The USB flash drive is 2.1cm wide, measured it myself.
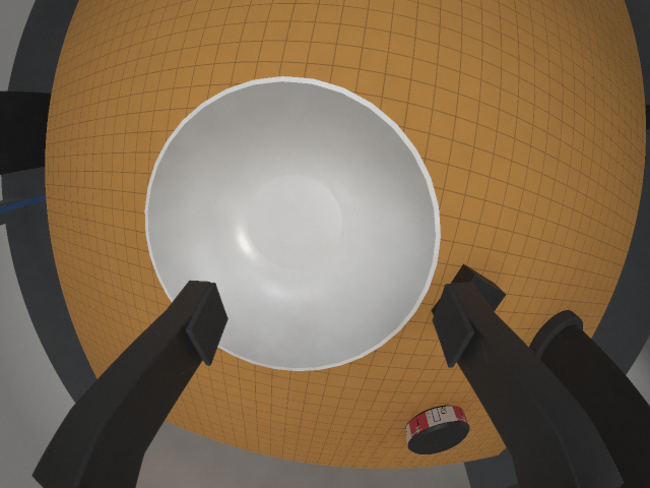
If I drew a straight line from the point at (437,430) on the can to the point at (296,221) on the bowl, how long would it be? 28.7cm
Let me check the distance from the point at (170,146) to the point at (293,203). 9.9cm
